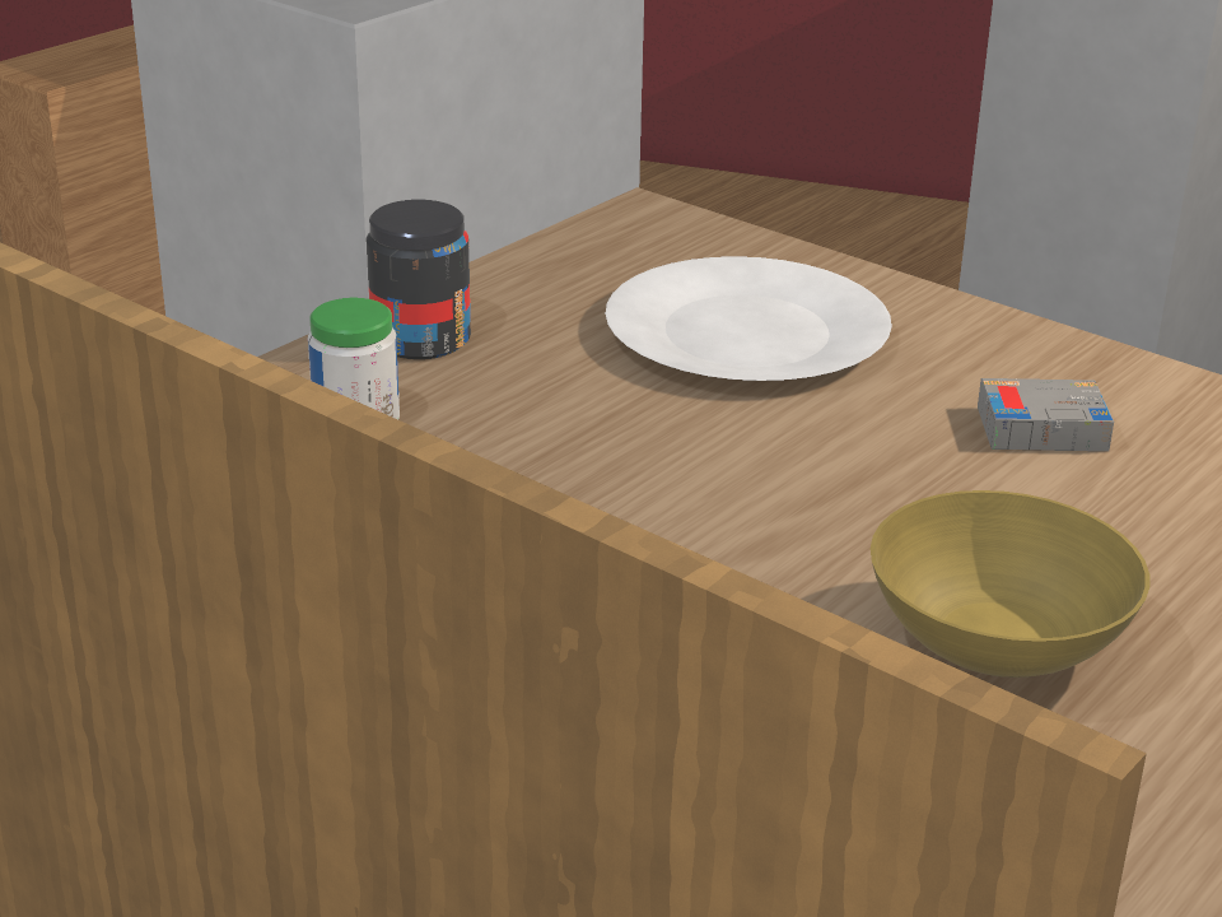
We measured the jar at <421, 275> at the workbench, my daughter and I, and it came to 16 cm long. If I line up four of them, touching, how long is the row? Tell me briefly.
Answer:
That would be 64 cm.
